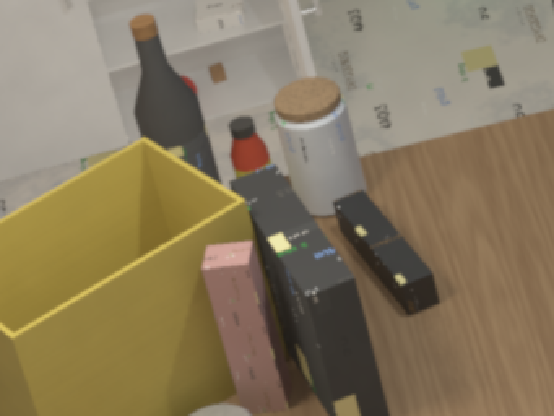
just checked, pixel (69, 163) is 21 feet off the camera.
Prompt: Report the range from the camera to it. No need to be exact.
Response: 21 feet

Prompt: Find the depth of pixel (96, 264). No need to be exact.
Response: approximately 13 feet

